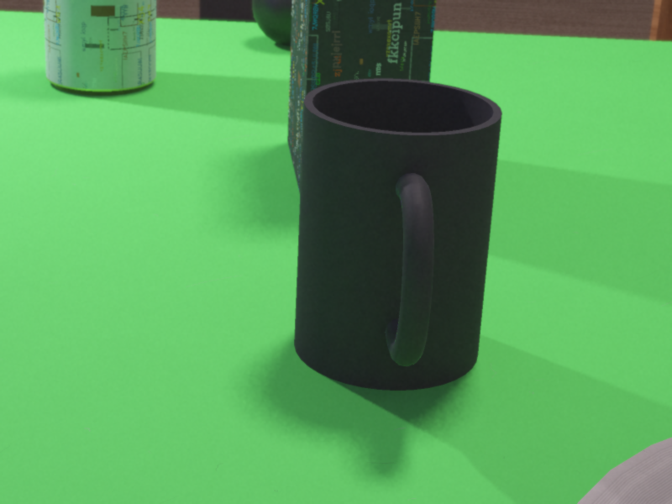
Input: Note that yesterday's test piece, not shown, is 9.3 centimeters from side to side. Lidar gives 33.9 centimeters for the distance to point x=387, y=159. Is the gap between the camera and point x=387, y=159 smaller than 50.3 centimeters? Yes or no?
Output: yes
